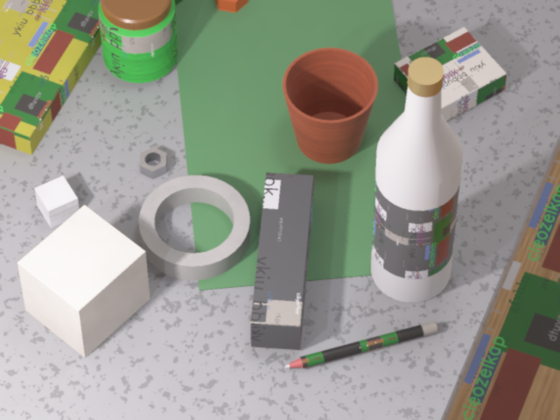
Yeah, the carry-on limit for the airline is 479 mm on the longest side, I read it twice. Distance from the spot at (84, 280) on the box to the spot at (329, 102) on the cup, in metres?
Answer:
0.34m.
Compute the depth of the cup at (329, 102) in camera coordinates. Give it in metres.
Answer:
2.31m.
